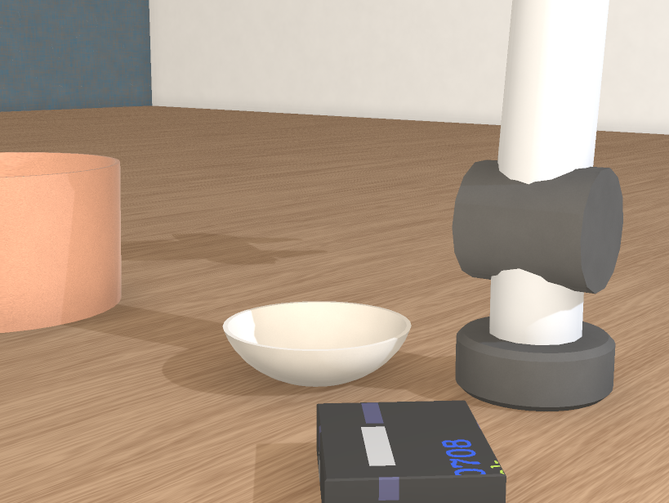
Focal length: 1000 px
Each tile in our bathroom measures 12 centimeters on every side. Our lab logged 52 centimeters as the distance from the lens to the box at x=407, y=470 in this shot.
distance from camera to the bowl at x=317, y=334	83.5 centimeters
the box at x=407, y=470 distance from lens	52 centimeters
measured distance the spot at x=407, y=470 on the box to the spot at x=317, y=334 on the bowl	32.2 centimeters
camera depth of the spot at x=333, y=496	51.1 centimeters
